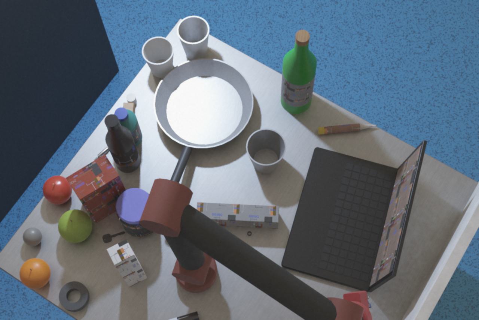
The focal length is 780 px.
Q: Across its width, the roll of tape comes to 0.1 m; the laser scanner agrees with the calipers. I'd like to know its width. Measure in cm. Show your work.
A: Actual size = 10.0 cm, as given
No estimate is needed, so the answer is 10.0 cm.
